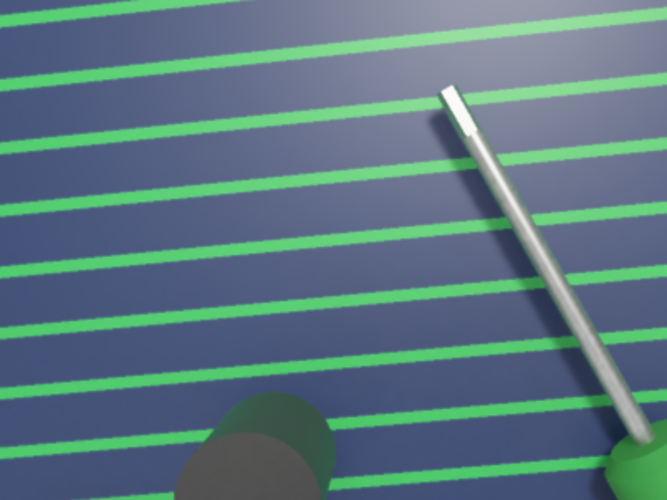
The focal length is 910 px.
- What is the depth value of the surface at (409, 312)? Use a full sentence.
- Measured from the camera, the surface at (409, 312) is 0.192 meters away.
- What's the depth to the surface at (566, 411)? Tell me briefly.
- The surface at (566, 411) sits 0.19 meters from the camera.
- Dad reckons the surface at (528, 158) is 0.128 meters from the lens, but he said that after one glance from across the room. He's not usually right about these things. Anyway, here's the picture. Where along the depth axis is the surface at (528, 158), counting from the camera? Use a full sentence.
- Measured from the camera, the surface at (528, 158) is 0.188 meters away.
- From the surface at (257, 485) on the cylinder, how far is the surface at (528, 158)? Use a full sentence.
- As the crow flies, the surface at (257, 485) on the cylinder to the surface at (528, 158) is 0.086 meters.
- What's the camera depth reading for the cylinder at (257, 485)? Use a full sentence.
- The camera sees the cylinder at (257, 485) at a depth of 0.16 meters.
